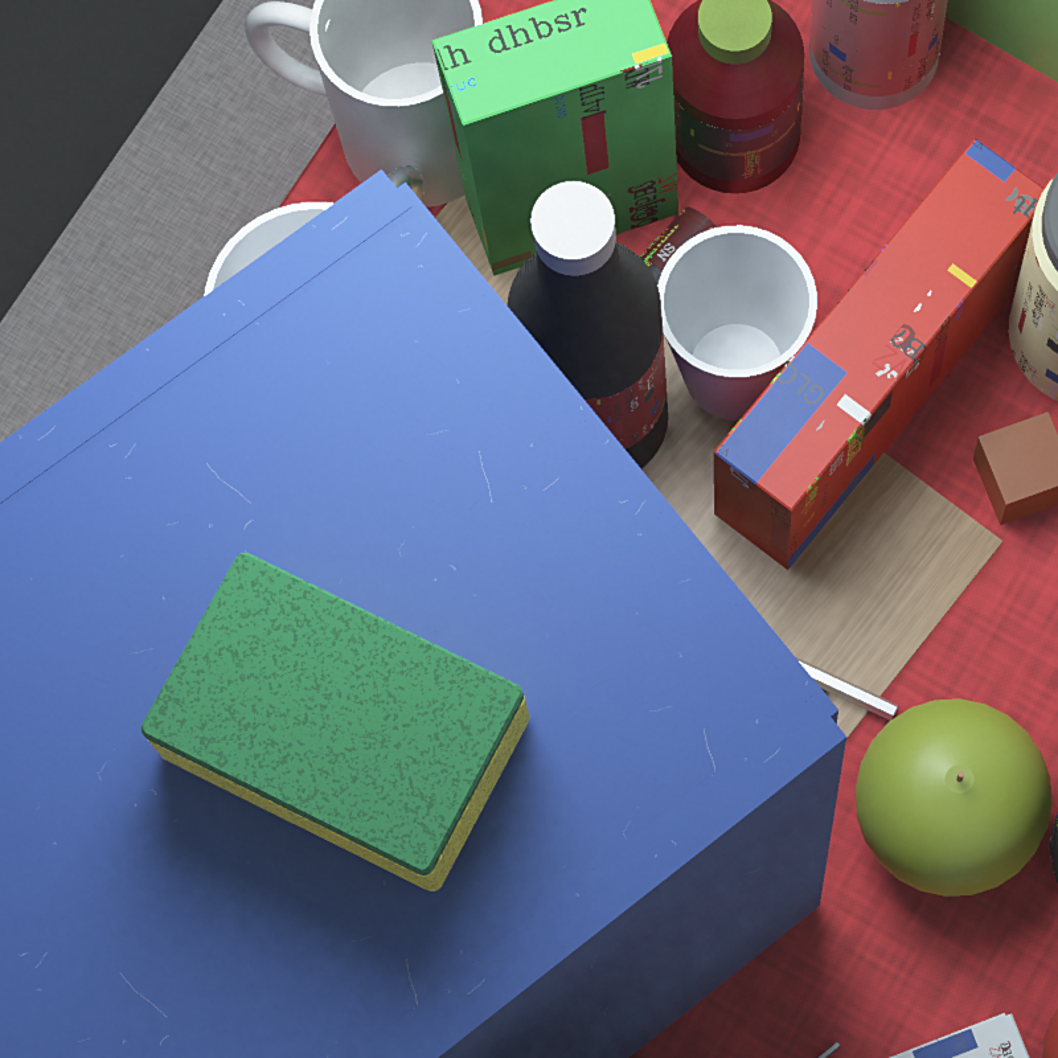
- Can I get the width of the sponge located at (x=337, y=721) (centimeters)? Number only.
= 6.7
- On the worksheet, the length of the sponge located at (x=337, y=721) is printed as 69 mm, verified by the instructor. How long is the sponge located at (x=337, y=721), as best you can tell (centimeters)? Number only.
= 6.9
